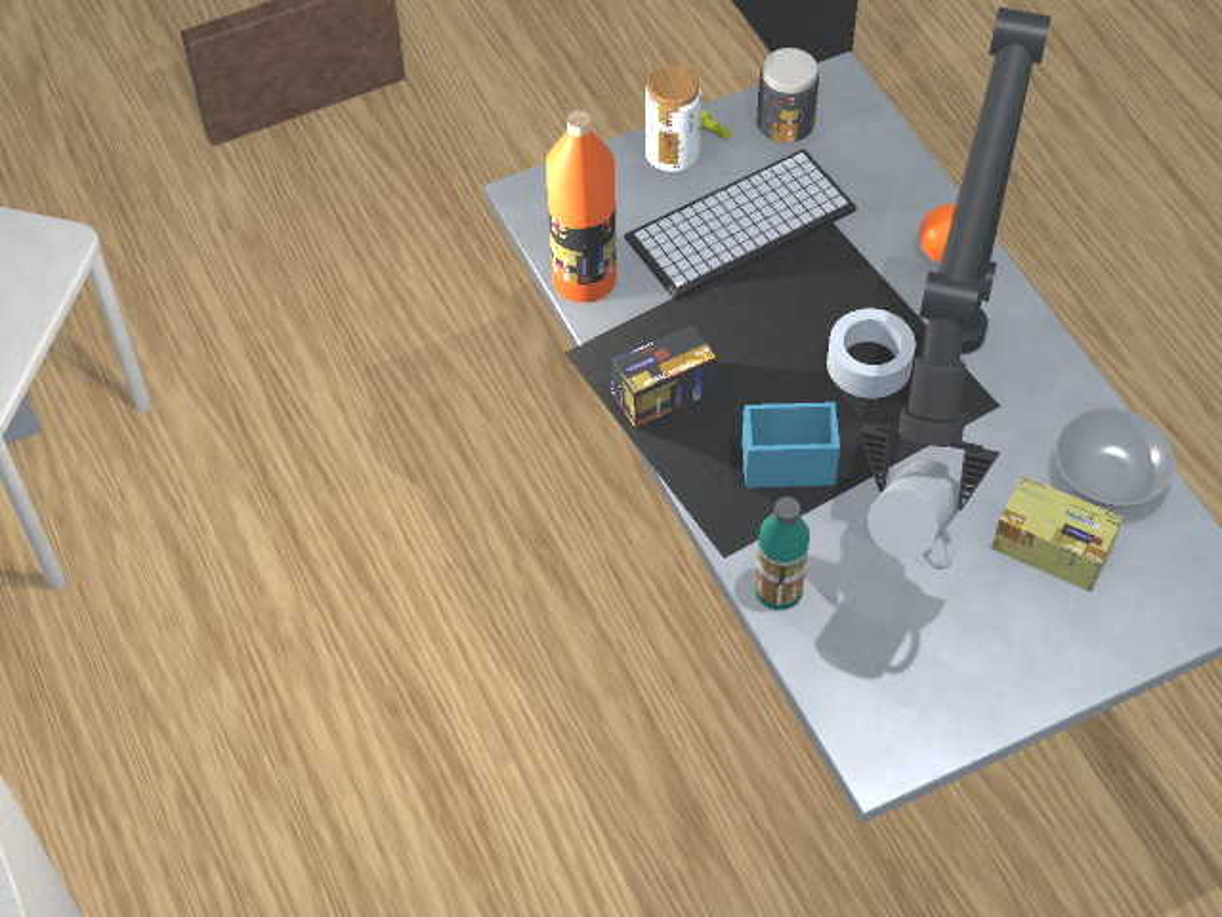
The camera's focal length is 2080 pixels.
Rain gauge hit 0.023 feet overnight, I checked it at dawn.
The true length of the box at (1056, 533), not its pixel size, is 0.4 feet.
